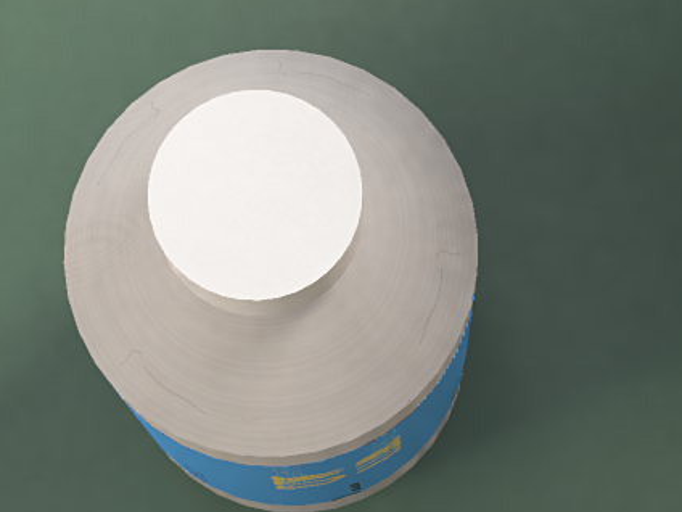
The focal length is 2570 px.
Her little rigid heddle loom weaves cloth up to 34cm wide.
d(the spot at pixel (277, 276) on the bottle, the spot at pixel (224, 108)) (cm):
2.5
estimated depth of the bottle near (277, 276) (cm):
35.6
